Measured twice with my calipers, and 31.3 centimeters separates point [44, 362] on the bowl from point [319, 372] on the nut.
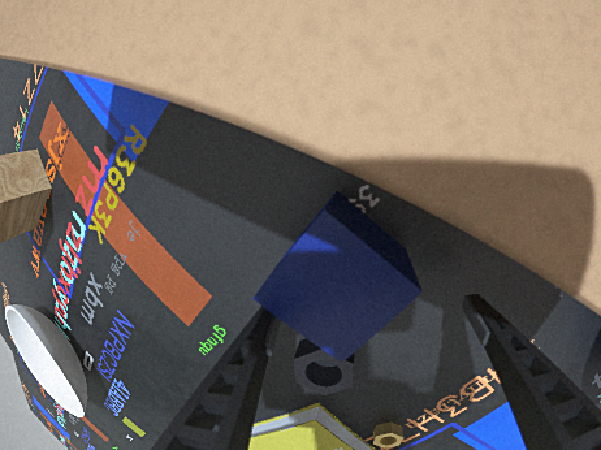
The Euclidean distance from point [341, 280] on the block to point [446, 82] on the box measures 6.4 centimeters.
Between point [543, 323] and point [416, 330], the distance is 7 centimeters.
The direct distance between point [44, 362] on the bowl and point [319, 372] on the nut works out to 31.3 centimeters.
